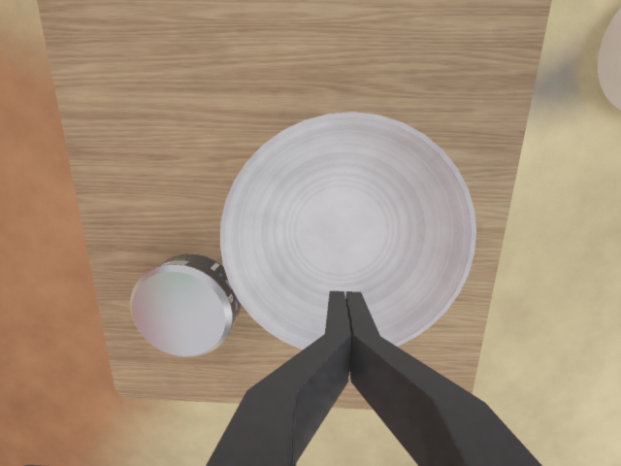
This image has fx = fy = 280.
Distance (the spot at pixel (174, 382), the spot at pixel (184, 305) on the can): 4.8 inches
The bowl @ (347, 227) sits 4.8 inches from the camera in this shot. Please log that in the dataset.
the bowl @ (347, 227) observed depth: 4.8 inches
